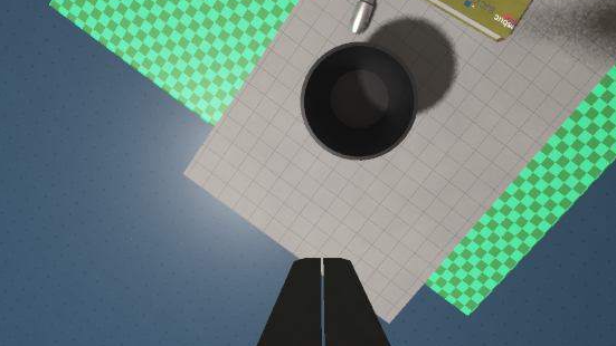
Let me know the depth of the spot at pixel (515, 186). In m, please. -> 0.424 metres
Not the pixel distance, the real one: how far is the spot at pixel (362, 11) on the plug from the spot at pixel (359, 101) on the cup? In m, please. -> 0.083 metres
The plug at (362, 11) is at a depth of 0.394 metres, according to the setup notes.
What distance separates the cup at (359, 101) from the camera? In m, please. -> 0.422 metres
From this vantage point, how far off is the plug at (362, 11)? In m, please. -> 0.394 metres
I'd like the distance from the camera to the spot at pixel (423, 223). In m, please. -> 0.442 metres
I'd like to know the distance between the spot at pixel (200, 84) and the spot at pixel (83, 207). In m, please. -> 0.911 metres
